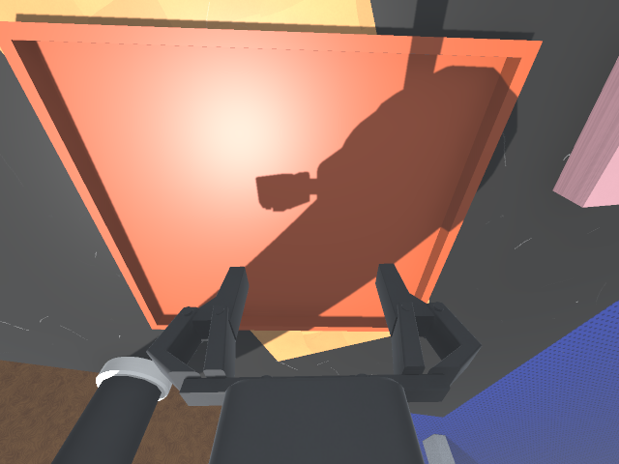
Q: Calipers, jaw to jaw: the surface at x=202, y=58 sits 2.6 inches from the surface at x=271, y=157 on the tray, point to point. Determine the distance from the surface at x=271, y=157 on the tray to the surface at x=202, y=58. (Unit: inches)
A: 2.6
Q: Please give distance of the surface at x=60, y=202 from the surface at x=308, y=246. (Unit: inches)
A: 7.8
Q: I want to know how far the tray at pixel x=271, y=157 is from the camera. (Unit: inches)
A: 7
